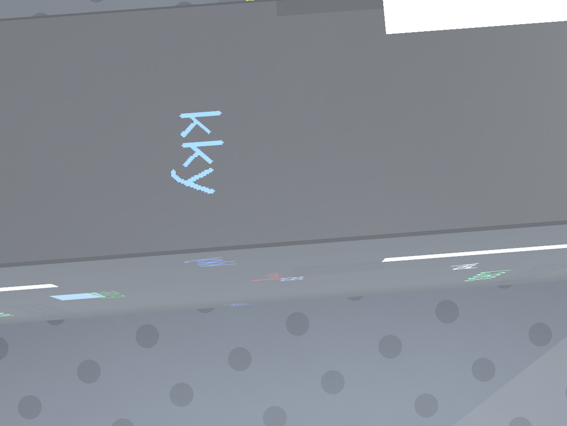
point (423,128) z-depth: 0.235 m
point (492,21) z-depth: 0.238 m
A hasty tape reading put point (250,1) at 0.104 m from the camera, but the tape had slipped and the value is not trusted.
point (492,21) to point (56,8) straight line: 0.246 m
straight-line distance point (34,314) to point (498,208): 0.202 m
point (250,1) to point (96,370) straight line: 0.218 m
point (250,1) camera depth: 0.239 m
